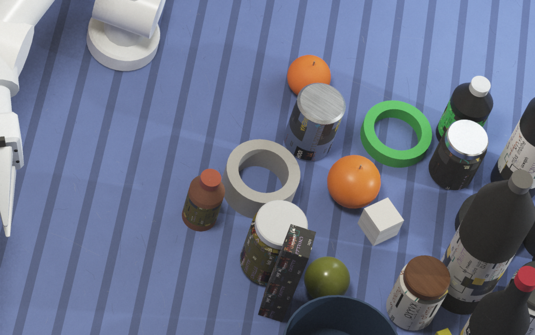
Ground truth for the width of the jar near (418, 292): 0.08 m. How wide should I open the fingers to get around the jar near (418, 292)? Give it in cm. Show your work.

True size ≈ 8.0 cm, as given
There's nothing to calculate: the width is 8.0 cm.
